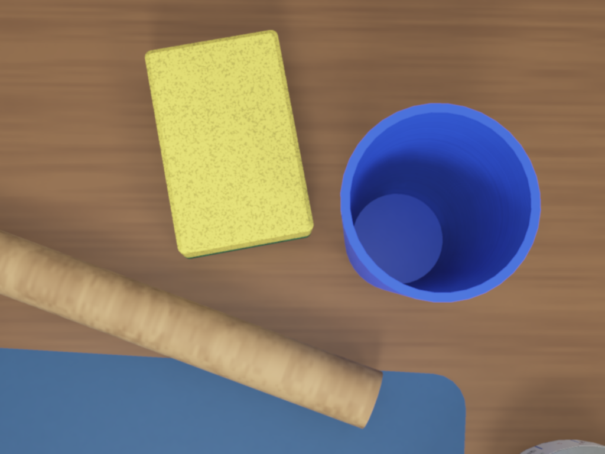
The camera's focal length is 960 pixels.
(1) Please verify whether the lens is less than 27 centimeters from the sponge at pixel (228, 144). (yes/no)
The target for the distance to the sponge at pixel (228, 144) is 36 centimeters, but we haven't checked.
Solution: No
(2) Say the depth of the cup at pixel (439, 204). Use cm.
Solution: 41 centimeters
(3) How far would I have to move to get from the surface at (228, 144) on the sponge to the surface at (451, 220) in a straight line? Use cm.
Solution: 10 centimeters
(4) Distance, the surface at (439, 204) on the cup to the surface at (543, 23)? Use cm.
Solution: 10 centimeters
